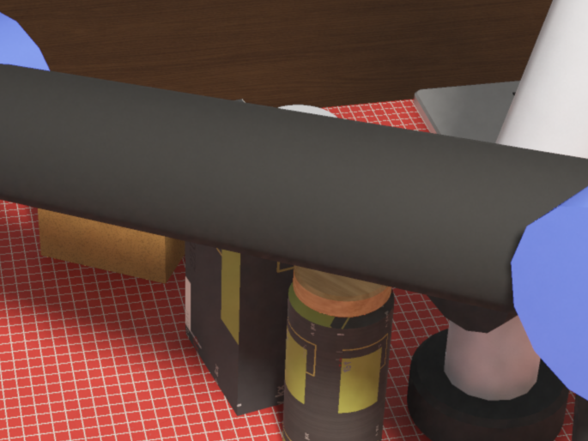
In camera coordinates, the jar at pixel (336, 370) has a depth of 35.1in.
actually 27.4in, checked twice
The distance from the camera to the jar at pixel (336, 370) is 27.4in.
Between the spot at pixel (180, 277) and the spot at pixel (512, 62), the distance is 69.2in.
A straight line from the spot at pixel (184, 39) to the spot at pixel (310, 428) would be 74.9in long.
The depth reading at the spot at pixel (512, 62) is 100.1in.
